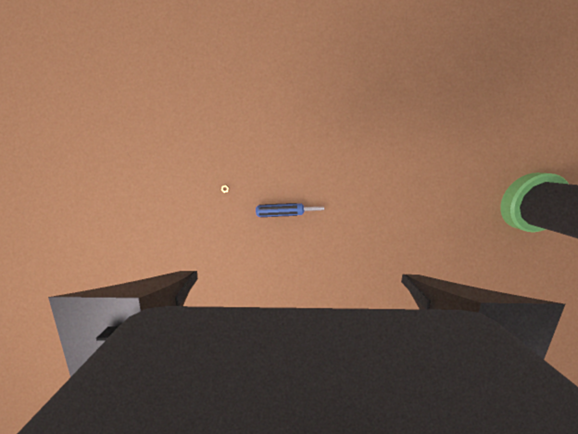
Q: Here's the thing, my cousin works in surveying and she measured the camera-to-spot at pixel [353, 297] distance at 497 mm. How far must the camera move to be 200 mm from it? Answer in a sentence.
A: That would be 297 mm.
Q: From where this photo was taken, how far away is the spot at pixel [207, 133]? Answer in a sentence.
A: The spot at pixel [207, 133] sits 410 mm from the camera.
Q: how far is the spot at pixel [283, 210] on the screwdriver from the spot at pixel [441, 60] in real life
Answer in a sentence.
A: Measured in 3D, the distance from the spot at pixel [283, 210] on the screwdriver to the spot at pixel [441, 60] is 359 mm.
